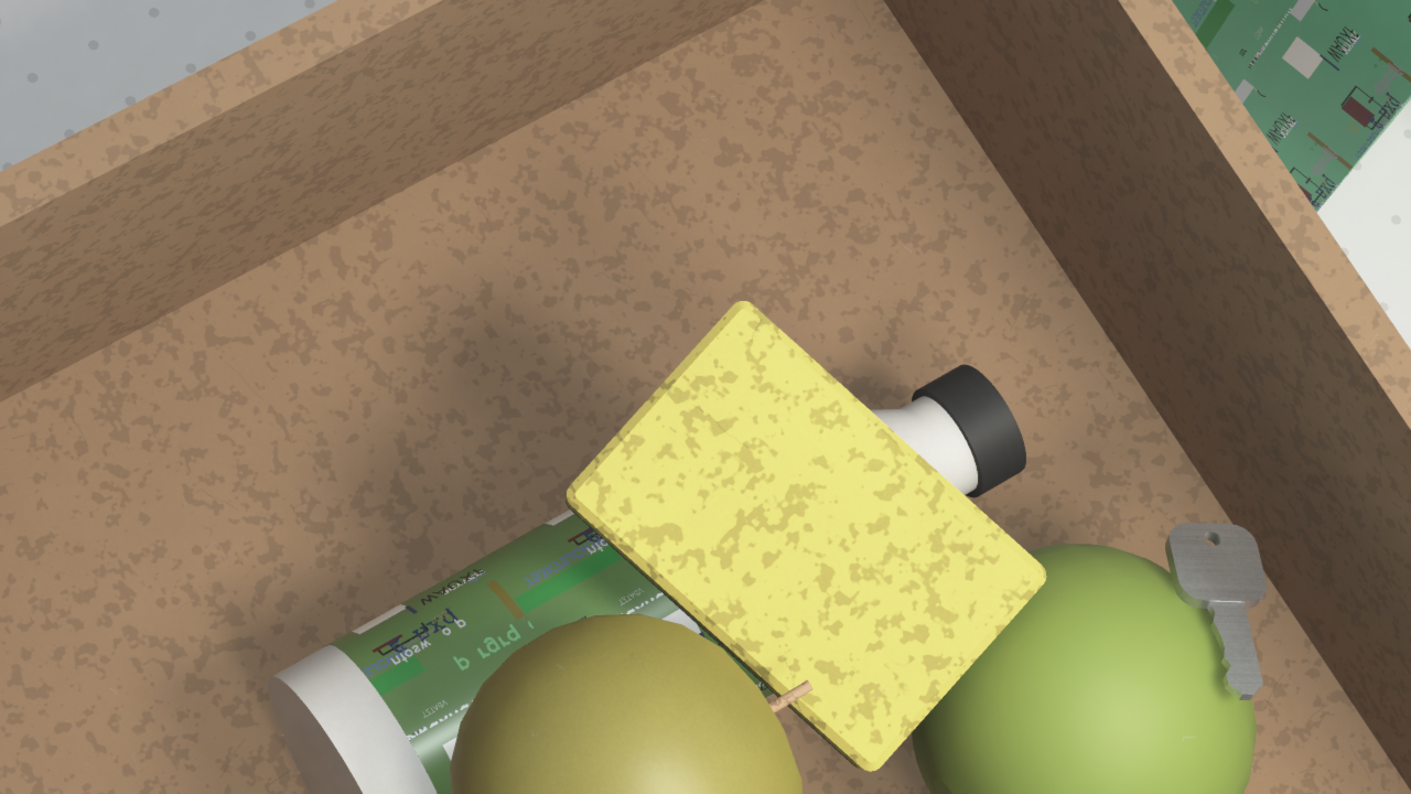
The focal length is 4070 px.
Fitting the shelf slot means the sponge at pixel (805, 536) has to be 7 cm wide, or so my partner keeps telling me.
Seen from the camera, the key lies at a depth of 94 cm.
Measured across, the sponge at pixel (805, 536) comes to 6 cm.
